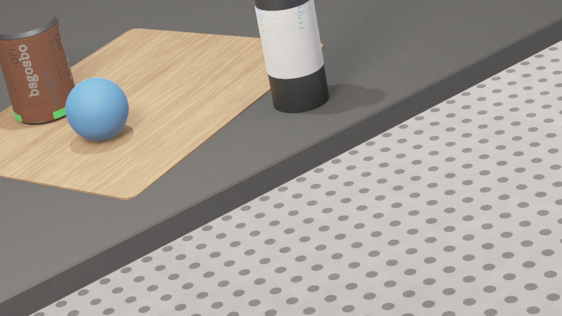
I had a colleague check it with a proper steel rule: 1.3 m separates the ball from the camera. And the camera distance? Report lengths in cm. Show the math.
Distance from the camera = 130.0 cm (your figure)
There's nothing to calculate: the depth is 130.0 cm.
